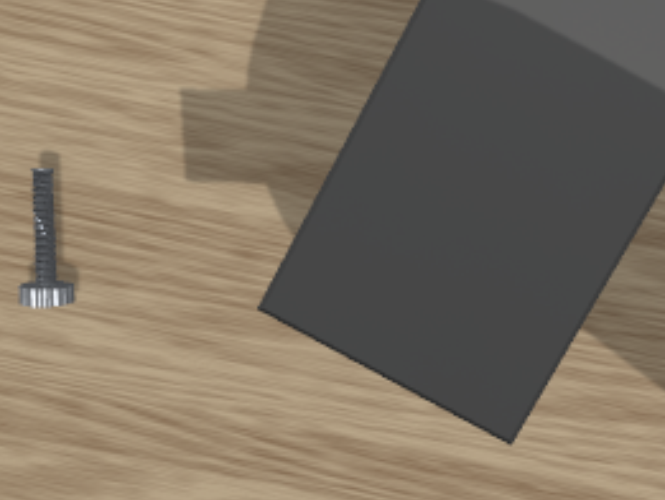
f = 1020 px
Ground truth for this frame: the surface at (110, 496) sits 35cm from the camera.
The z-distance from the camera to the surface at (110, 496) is 35cm.
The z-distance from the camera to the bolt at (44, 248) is 32.9cm.
